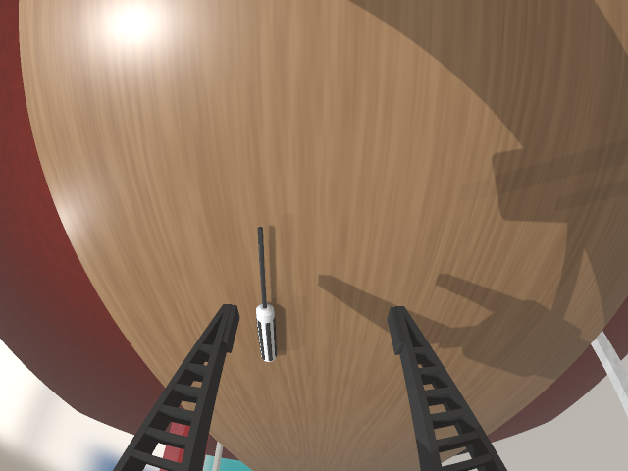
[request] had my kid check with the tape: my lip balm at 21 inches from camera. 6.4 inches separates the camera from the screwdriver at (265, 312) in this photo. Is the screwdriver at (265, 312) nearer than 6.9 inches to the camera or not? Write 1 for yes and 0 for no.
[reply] 1
